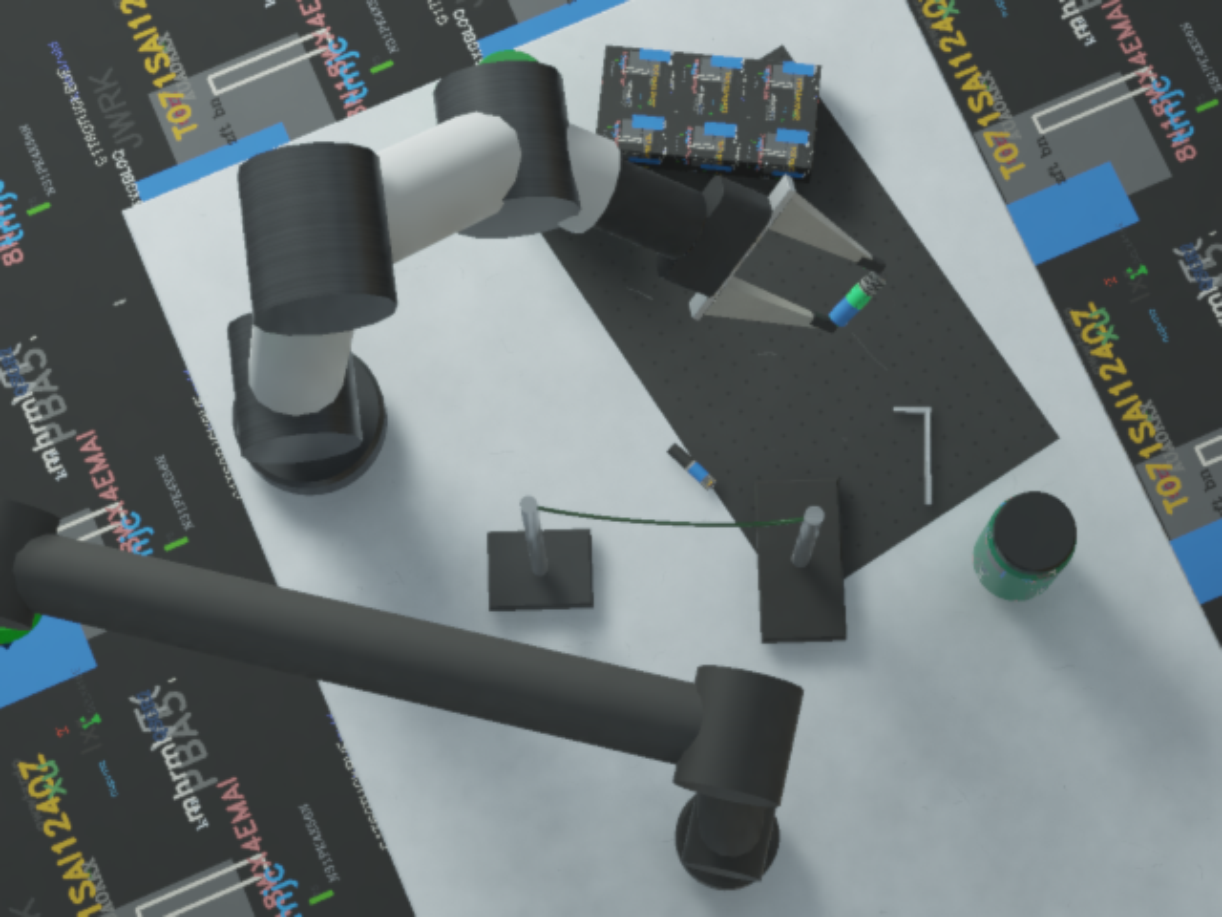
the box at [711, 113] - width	0.09 metres
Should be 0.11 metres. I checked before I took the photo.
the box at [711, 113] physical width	0.11 metres
